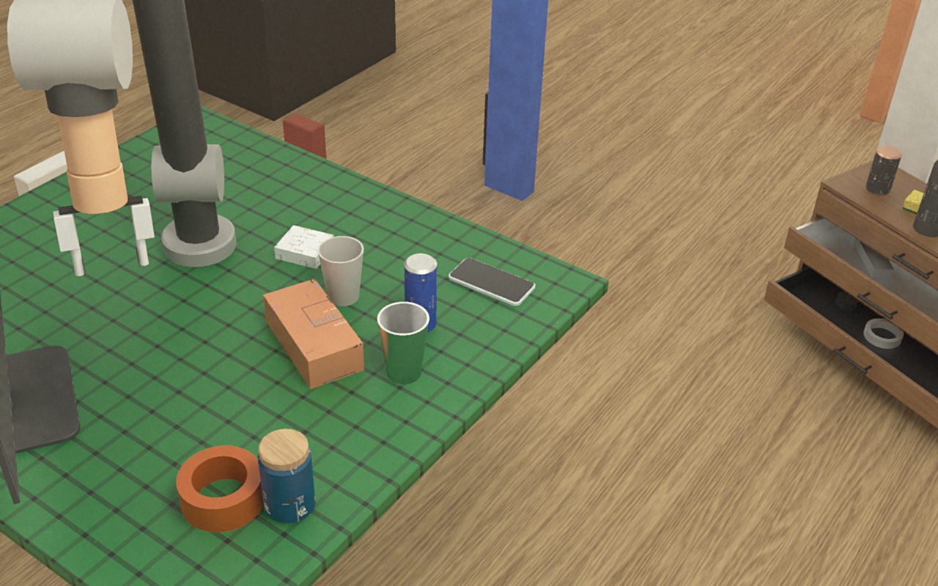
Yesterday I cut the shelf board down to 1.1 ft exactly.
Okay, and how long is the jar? 0.4 ft
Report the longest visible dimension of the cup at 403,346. 0.4 ft
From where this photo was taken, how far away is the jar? 4.7 ft
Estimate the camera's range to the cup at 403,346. 5.5 ft
